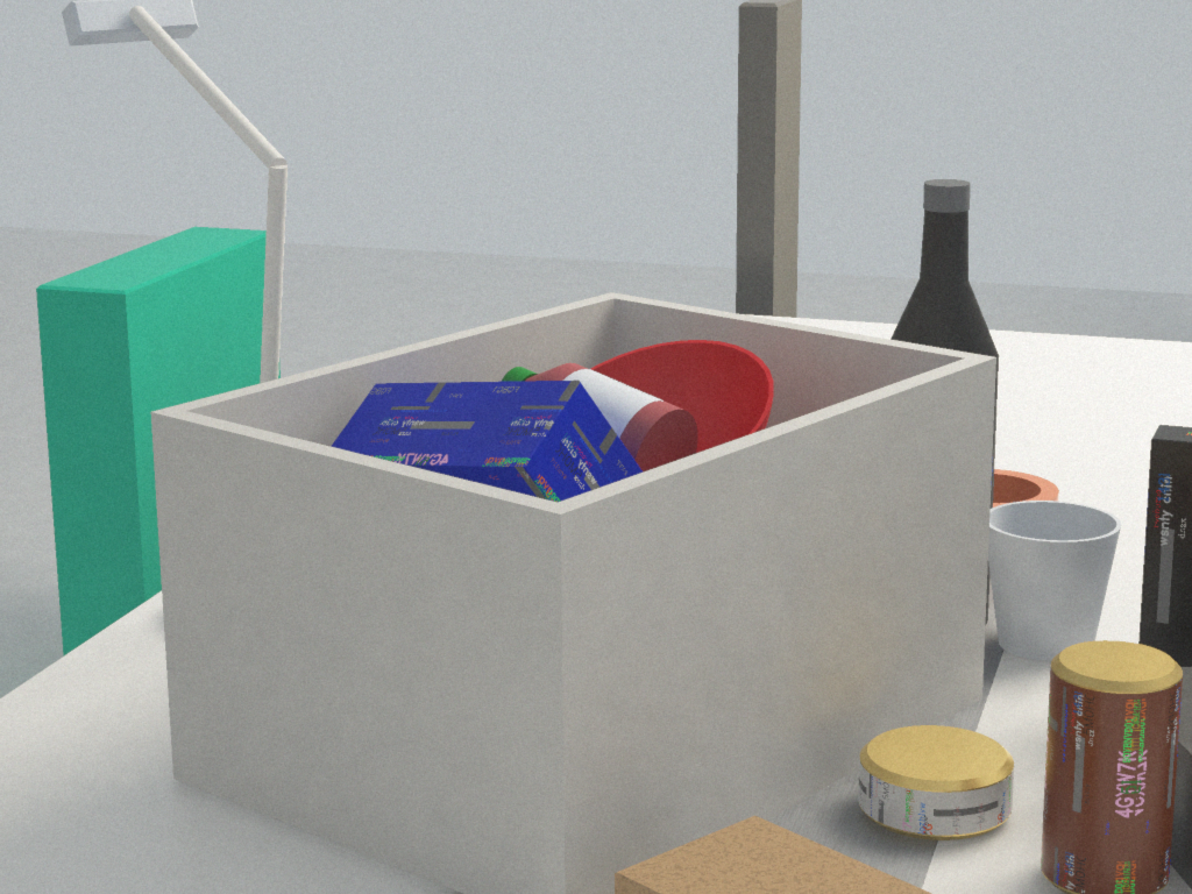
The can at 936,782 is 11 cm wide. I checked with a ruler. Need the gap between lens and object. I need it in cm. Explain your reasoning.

Real size = 11.0 cm, as given
Edges: (859, 782), (1013, 782)
Size in pixels = 1013 - 859 = 154 px
Focal length ≈ 2330 px
Distance from the camera = focal length · real size / size in pixels = 2330 · 11.0 / 154 = 166.4 cm
